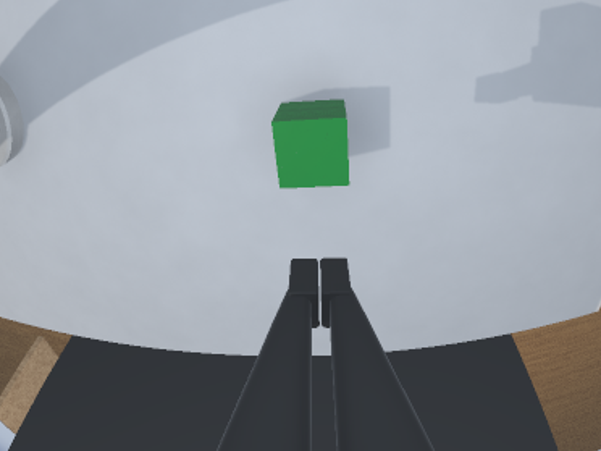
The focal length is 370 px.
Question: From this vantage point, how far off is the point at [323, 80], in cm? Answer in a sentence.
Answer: It's roughly 22.4 centimetres from the lens.

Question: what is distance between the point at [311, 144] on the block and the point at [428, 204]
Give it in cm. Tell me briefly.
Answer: 11.8 centimetres

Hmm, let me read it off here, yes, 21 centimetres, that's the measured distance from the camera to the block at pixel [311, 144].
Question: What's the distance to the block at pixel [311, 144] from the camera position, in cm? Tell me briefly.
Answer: 21 centimetres from the camera.

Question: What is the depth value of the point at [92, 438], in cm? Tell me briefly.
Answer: 54.6 centimetres from the camera.

